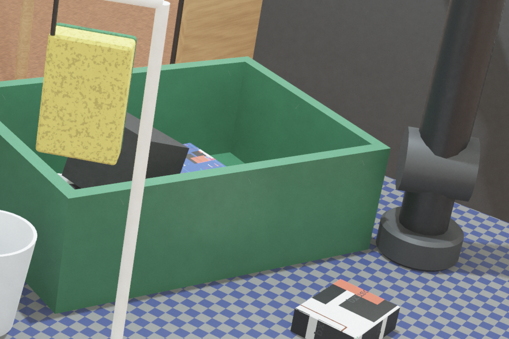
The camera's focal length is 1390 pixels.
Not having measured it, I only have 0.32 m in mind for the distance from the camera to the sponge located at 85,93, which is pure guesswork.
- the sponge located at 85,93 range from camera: 0.934 m
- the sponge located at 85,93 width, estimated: 0.058 m
